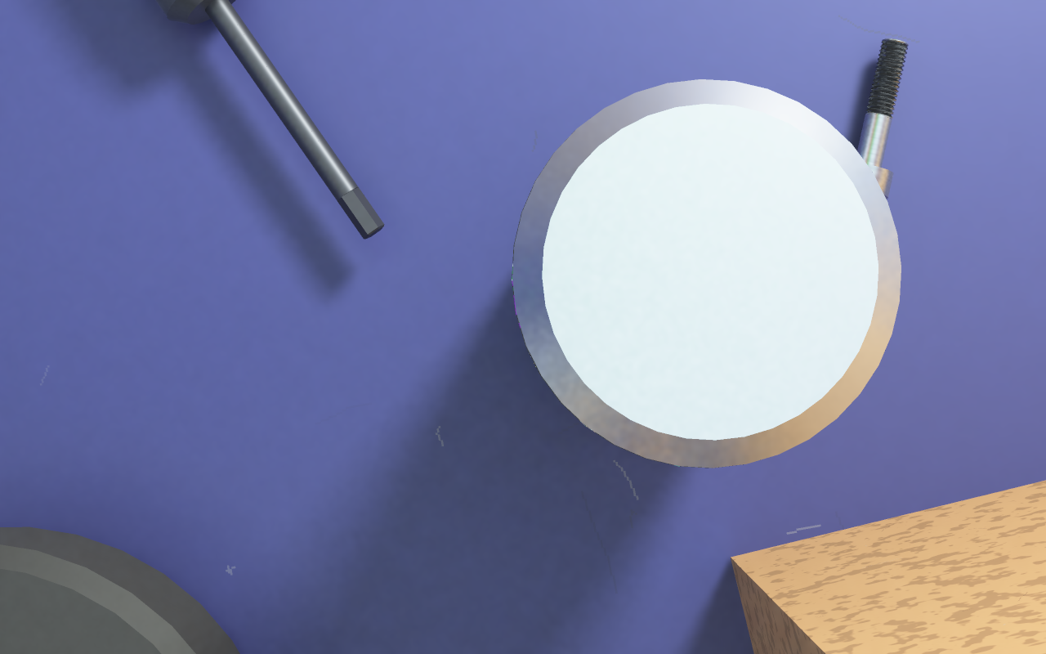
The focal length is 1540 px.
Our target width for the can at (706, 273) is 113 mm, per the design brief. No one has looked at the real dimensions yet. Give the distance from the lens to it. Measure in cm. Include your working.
Physical size ~ 5.2 cm
Edges: (533, 360), (879, 187)
Size in the image = sqrt((879 - 533)**2 + (360 - 187)**2) = 387 px
Distance from the camera = focal length * physical size / size in the image = 1540 * 5.2 / 387 = 20.7 cm
